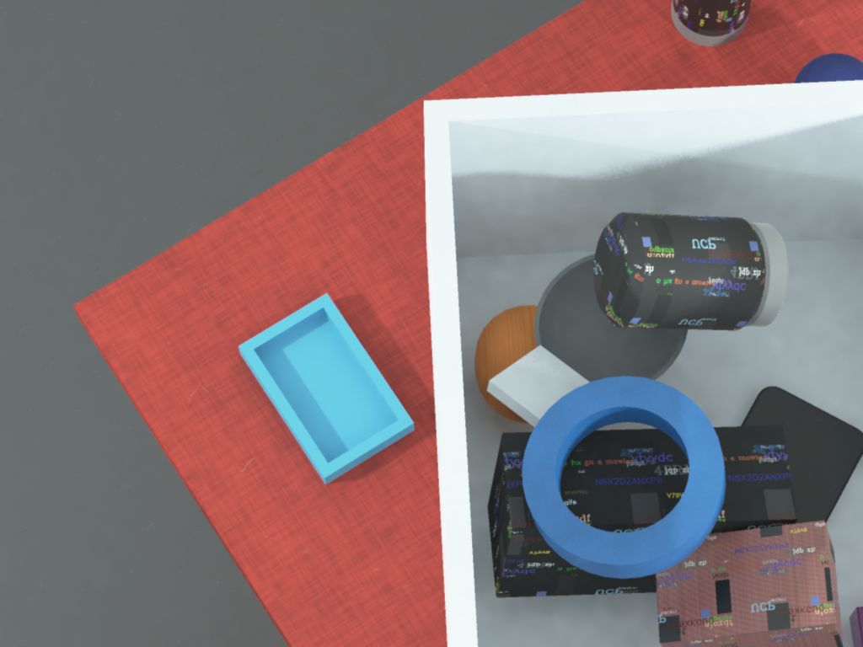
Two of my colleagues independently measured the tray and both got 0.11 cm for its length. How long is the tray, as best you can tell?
0.11 cm can't be right. It looks like about 0.11 m.
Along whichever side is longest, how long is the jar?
~0.11 m
